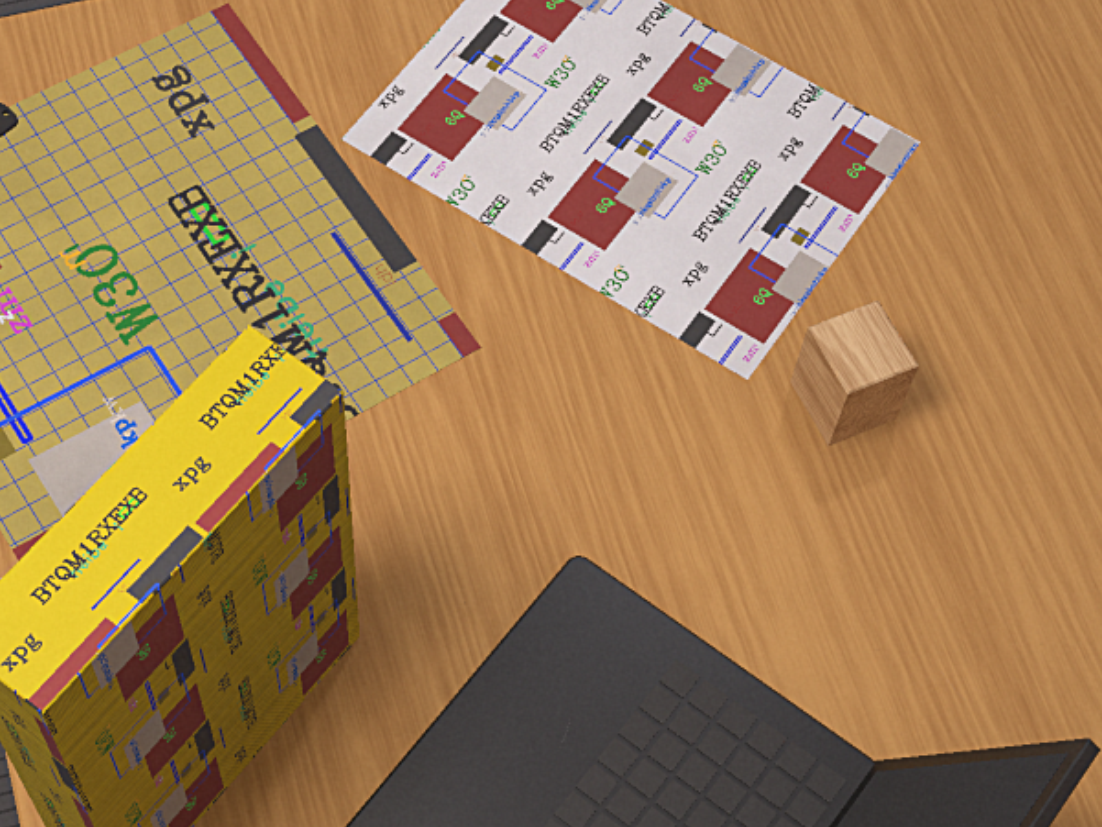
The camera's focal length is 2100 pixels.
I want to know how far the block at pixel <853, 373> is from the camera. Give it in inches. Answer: 46
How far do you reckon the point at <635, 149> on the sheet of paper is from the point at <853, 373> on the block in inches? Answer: 9.2
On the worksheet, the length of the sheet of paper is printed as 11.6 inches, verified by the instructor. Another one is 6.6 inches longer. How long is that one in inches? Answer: 18.2
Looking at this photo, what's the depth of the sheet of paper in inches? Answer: 51.5
